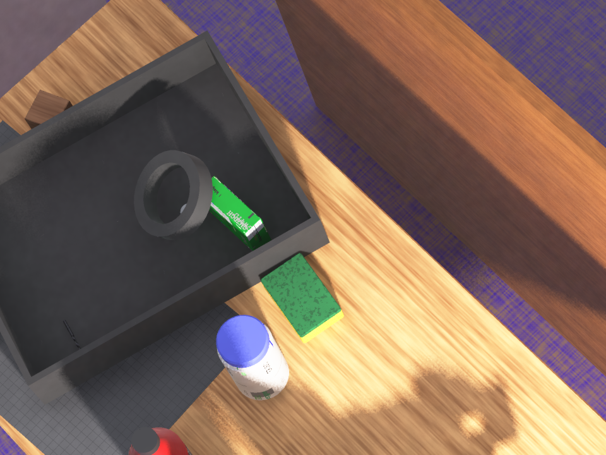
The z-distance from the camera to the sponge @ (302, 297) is 2.9 m.
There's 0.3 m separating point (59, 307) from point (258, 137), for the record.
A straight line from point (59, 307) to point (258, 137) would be 0.3 m long.
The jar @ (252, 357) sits 2.5 m from the camera.
